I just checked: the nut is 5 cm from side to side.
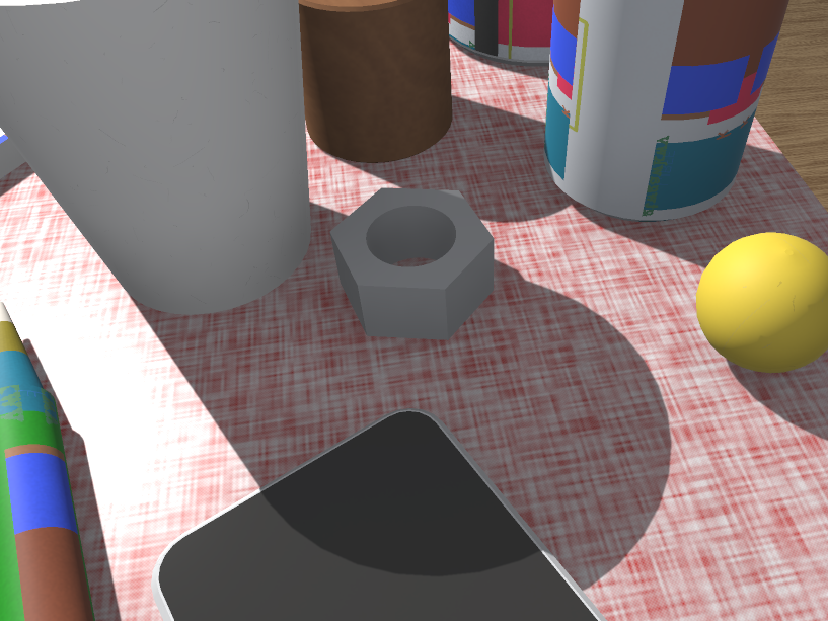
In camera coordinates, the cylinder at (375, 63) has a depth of 27 cm.
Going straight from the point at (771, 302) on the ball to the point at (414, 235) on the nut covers 12 cm.
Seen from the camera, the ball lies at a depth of 20 cm.
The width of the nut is 5 cm.
